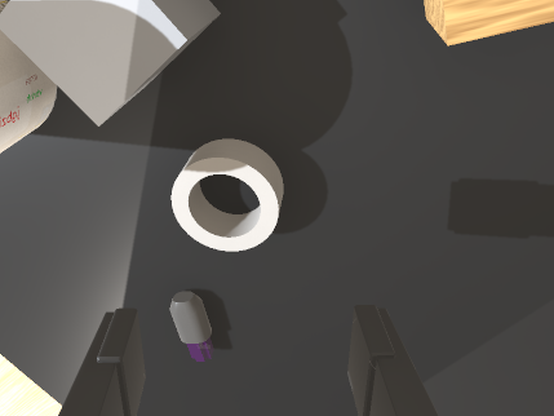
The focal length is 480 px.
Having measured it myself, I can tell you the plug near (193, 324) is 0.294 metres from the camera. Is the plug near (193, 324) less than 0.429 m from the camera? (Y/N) Y.
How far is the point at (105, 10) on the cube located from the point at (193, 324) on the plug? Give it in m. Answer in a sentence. As the crow flies, the point at (105, 10) on the cube to the point at (193, 324) on the plug is 0.193 m.
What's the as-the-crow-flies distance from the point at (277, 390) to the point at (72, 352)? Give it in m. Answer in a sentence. The 3D distance between the point at (277, 390) and the point at (72, 352) comes to 0.151 m.
